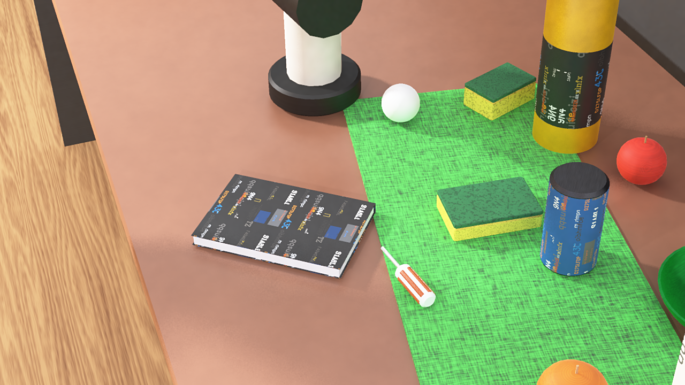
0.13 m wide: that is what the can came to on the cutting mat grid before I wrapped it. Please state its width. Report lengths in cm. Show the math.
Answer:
Real size ~ 13.0 cm (from the question)
So the width is 13.0 cm.
